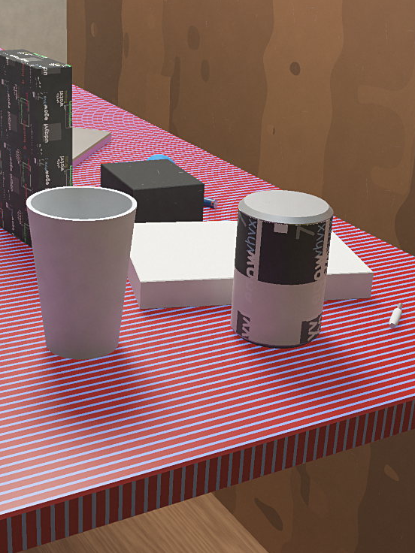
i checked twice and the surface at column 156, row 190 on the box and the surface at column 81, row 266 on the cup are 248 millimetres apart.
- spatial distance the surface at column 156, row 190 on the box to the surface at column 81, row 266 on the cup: 248 millimetres.
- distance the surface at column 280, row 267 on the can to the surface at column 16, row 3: 2993 millimetres.
